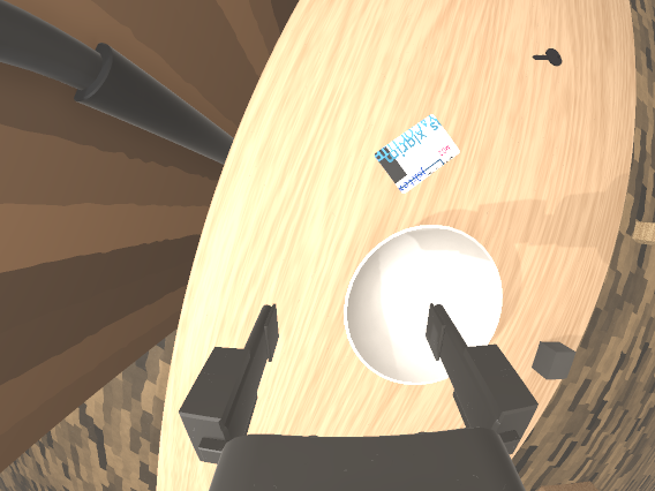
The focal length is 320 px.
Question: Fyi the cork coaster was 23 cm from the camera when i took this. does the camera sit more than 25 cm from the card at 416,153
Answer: Yes.

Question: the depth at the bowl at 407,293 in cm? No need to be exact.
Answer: Somewhere near 34 cm.

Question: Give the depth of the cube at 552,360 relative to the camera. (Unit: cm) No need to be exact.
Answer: Maybe 31 cm.

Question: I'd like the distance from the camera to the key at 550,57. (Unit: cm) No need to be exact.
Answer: Depth: 31 cm.

